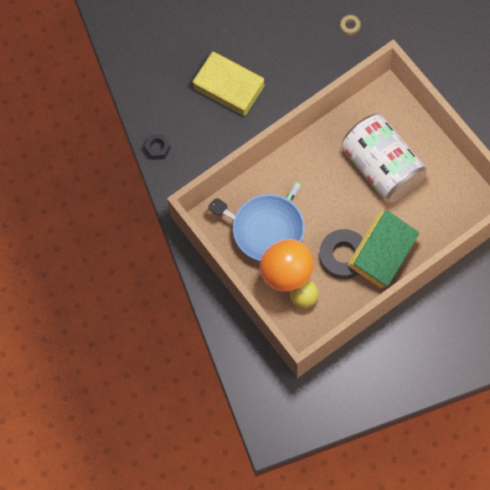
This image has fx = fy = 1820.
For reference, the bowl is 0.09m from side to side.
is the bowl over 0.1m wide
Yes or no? no
